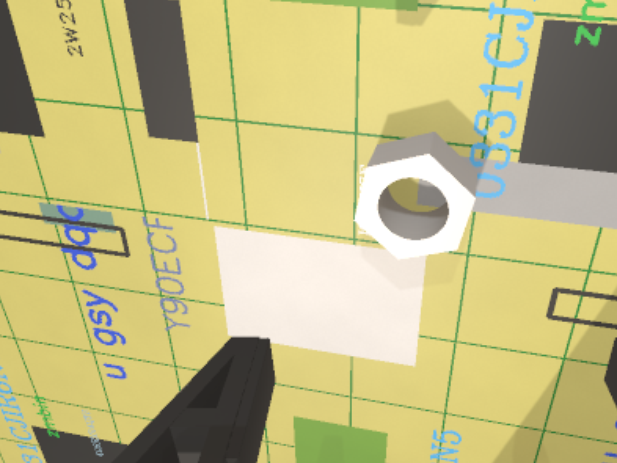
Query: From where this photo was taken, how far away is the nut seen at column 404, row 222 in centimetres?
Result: The nut seen at column 404, row 222 sits about 16.9 centimetres away.
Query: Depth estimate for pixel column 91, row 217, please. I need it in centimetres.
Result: Maybe 21.8 centimetres.
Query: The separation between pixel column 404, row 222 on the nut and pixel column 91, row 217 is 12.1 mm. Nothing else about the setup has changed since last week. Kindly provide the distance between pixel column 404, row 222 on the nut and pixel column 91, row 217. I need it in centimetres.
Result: It looks closer to 12.1 centimetres, so I'd double-check that 12.1 mm.
